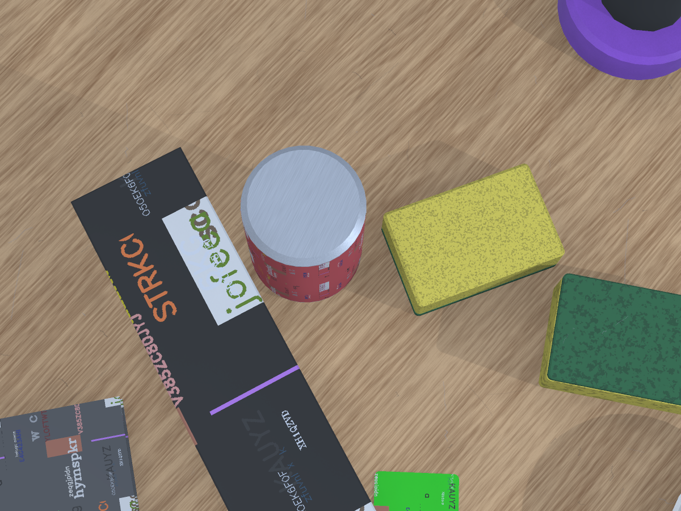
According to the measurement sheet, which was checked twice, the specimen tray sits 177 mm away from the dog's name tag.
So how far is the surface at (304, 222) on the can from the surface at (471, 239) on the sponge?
around 131 mm
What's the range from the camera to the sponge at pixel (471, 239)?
around 816 mm
